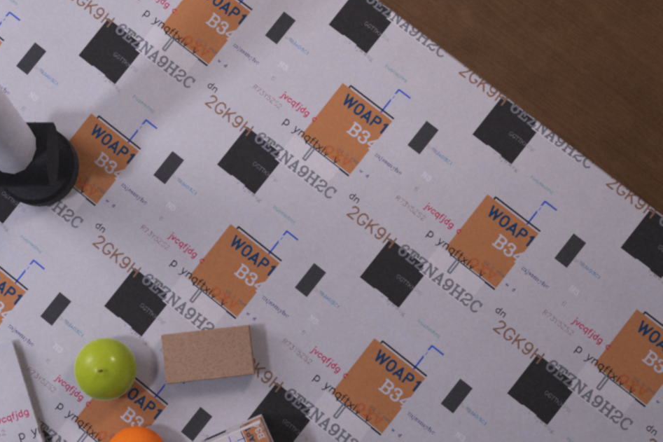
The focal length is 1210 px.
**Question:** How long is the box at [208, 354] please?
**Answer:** 87 mm

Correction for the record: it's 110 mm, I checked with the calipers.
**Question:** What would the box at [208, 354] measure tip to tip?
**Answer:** 110 mm

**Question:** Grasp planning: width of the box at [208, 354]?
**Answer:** 59 mm

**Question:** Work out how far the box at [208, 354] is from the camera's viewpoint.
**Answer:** 1493 mm

